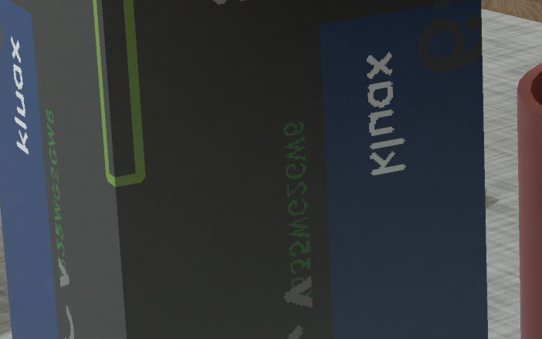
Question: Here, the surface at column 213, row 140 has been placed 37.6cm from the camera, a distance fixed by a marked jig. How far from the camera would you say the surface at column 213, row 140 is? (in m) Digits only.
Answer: 0.376

